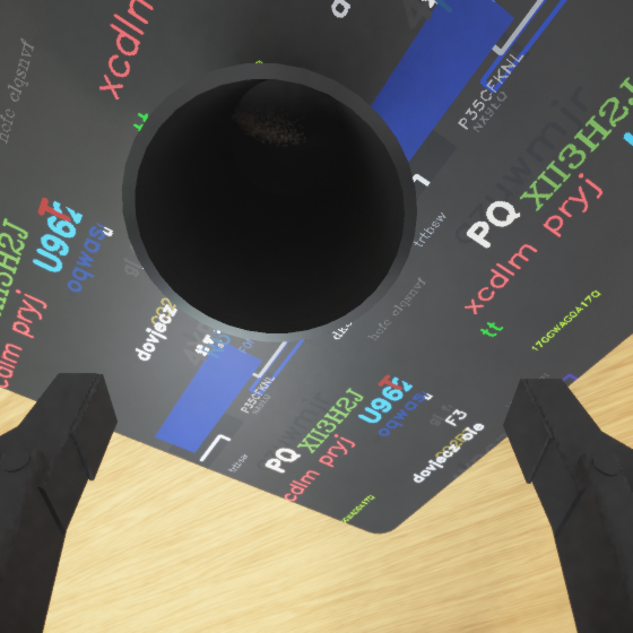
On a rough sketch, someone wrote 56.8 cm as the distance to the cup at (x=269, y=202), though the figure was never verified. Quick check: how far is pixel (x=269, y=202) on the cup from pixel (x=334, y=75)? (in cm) about 5.1 cm
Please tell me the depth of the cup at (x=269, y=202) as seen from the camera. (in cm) about 19.3 cm
